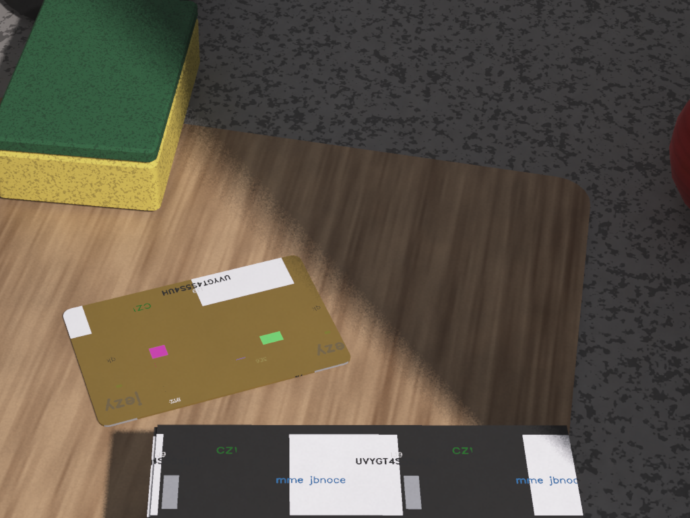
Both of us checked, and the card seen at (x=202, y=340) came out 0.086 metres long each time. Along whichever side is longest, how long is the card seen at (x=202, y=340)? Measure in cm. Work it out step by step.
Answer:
Physical size = 8.6 cm, as given
Answer: 8.6 cm
